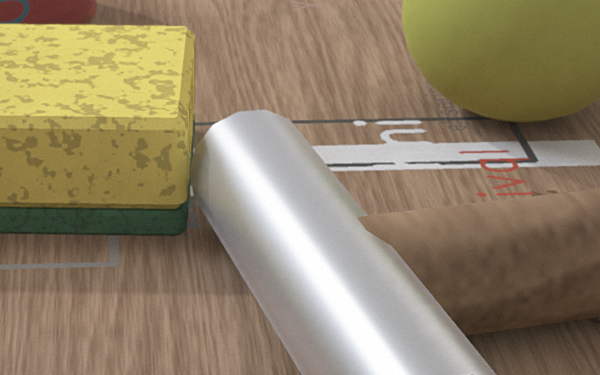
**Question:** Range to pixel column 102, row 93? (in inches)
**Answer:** 13.8 in.

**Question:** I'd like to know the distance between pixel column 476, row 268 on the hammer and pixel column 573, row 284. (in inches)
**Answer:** 0.8 in.

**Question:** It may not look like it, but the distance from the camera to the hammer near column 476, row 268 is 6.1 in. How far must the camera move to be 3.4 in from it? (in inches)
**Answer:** 2.7 in.

